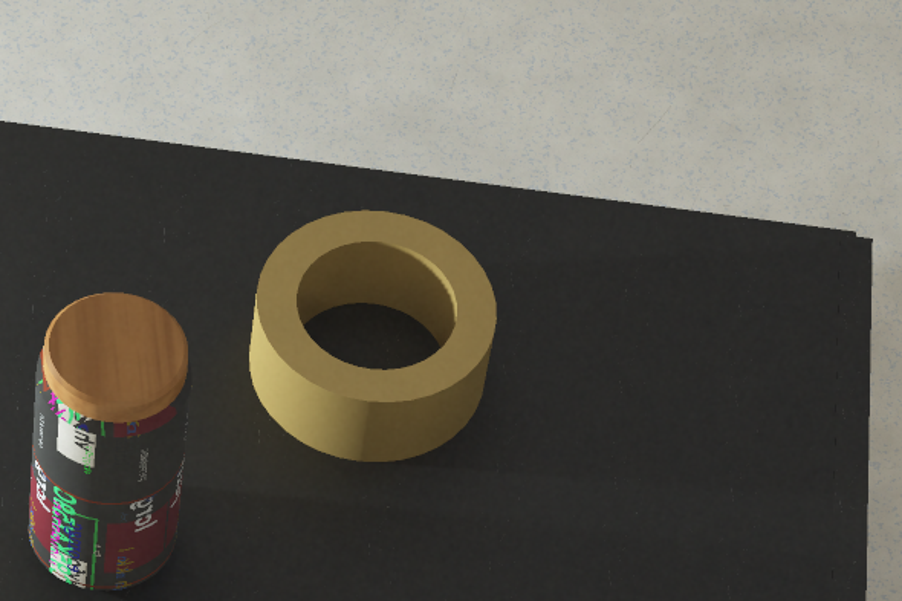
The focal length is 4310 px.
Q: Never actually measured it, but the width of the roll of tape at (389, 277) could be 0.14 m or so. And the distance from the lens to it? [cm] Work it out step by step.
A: True span ≈ 11.1 cm
Edges: (254, 314), (488, 357)
Span in pixels = √((488 - 254)² + (357 - 314)²) = 238 px
Distance = focal length × true span / span in pixels = 4310 × 11.1 / 238 = 201.0 cm
